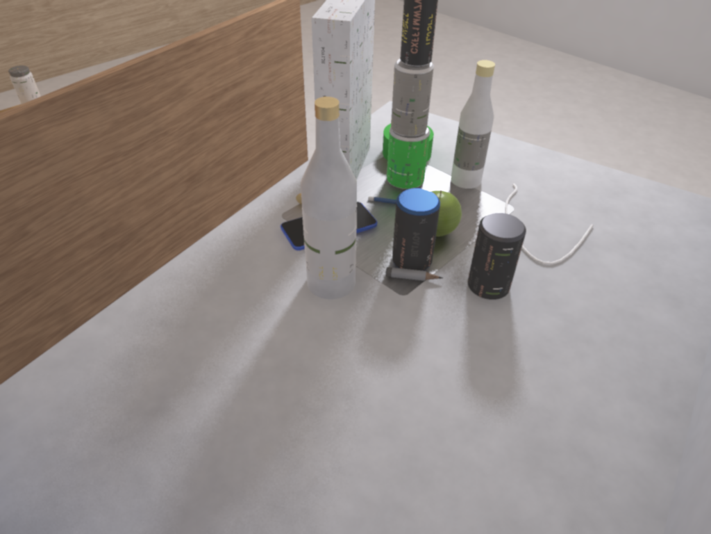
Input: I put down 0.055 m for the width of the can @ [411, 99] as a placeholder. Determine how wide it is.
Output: 0.063 m
